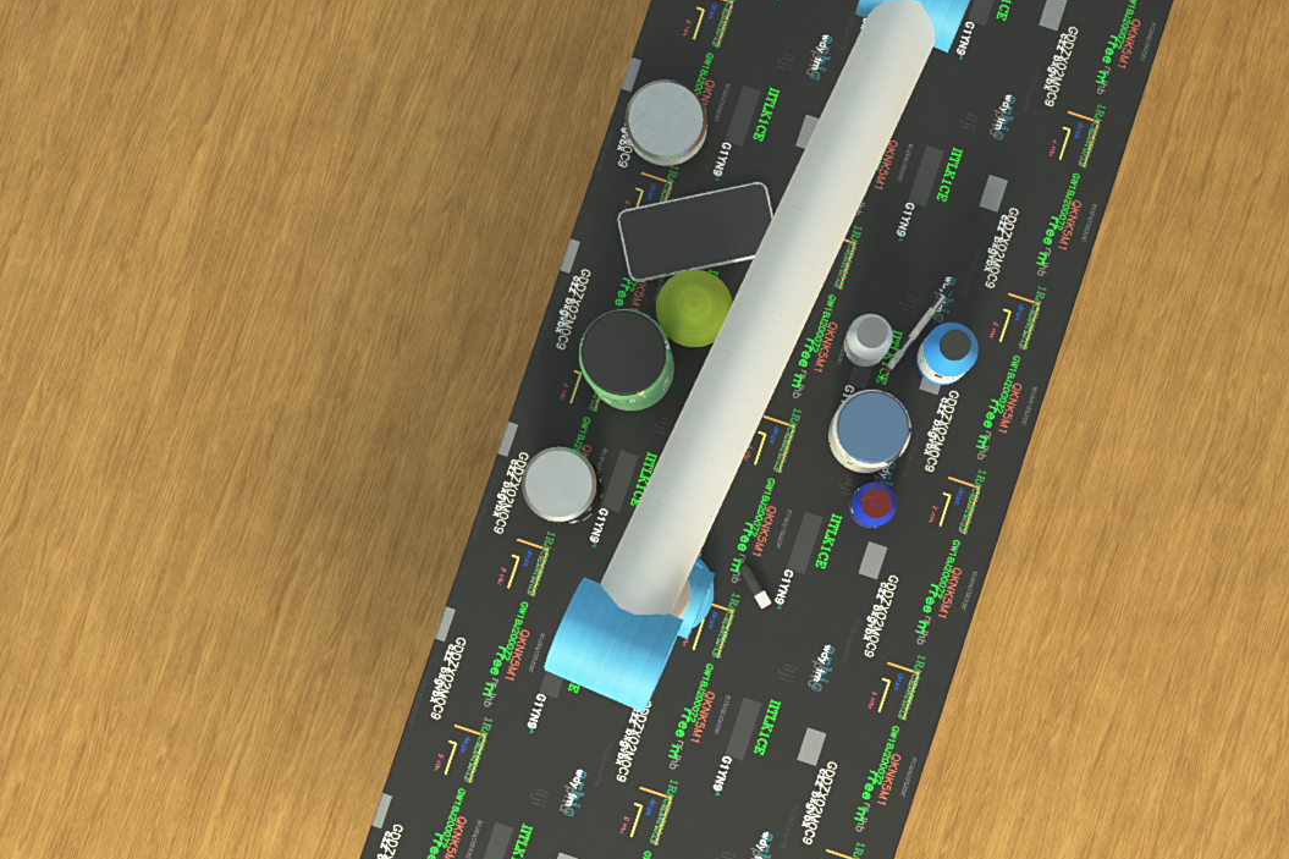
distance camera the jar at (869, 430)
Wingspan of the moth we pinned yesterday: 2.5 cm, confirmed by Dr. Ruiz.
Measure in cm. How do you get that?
Physical size ≈ 8.3 cm
Edges: (839, 460), (898, 402)
Size in pixels = √((898 - 839)² + (460 - 402)²) = 83 px
Focal length ≈ 2060 px
Distance = focal length · physical size / size in pixels = 2060 · 8.3 / 83 = 206.0 cm
